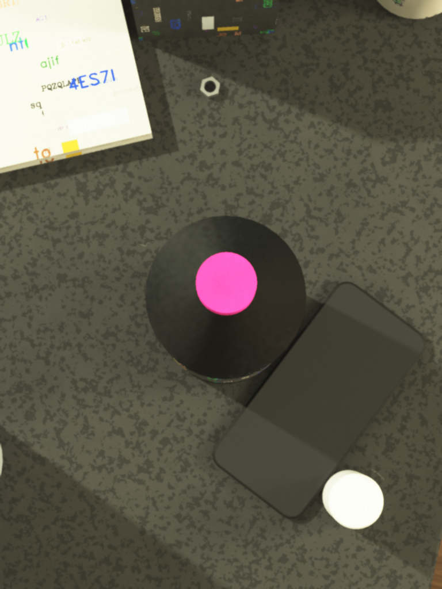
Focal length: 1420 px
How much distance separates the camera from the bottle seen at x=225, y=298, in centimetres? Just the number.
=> 69.4
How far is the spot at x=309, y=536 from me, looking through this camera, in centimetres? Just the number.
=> 99.3
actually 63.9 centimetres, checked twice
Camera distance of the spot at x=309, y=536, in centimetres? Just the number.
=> 63.9
